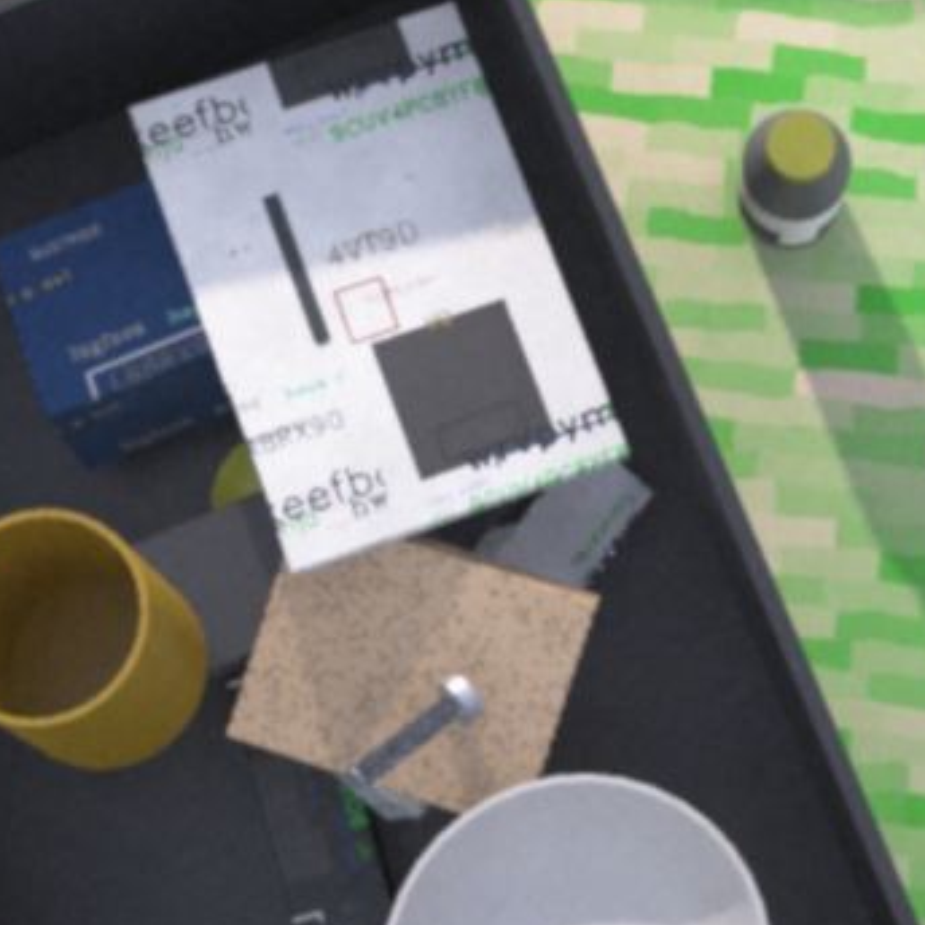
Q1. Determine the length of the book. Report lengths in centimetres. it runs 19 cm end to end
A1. Based on your figure, 19 cm.

